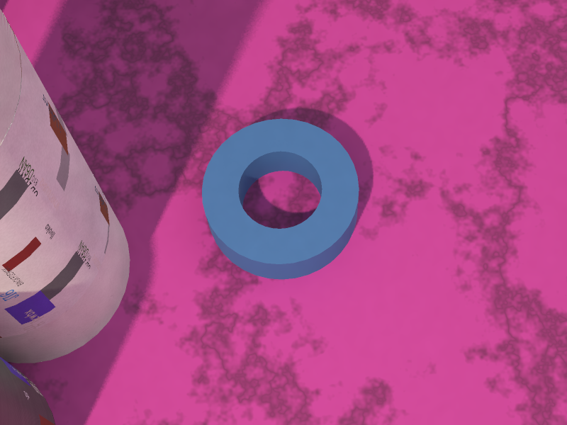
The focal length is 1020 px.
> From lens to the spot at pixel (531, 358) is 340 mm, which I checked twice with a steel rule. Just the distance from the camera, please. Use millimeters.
340 mm
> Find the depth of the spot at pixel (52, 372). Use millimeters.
346 mm
